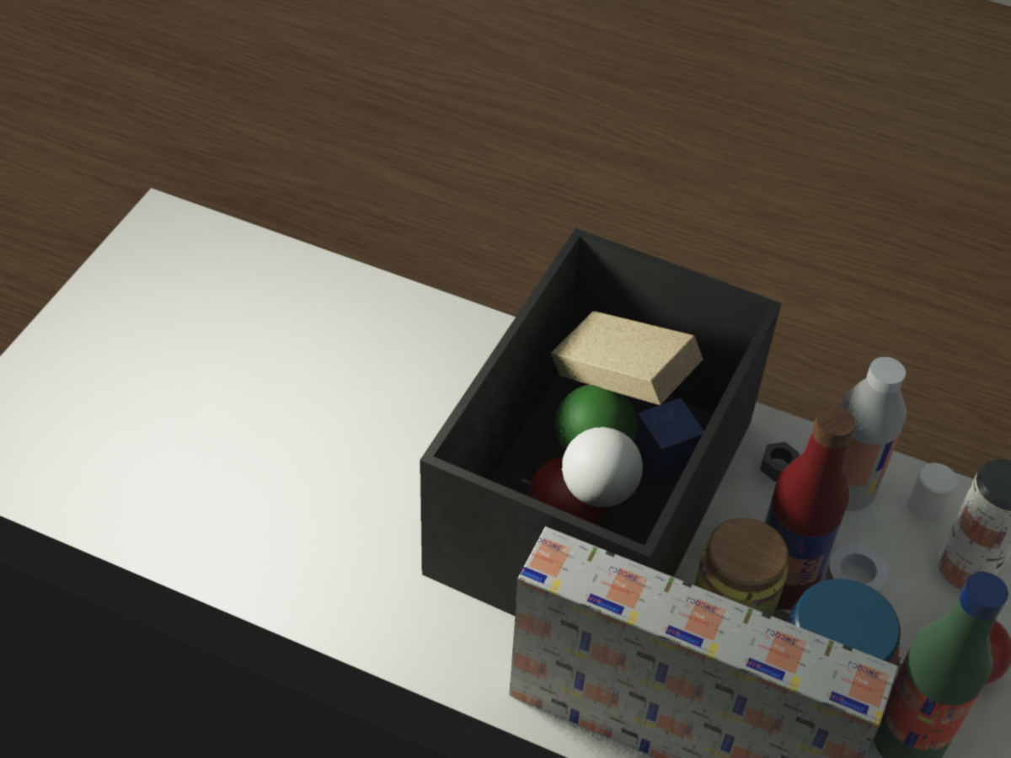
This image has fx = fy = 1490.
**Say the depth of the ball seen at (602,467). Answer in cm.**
121.8 cm.

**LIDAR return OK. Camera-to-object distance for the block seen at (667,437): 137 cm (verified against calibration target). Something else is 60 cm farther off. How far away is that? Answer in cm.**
197 cm.

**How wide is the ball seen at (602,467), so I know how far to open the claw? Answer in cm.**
6.5 cm.

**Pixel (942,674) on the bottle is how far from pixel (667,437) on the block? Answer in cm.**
35.5 cm.

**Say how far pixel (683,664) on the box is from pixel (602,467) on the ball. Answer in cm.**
19.1 cm.

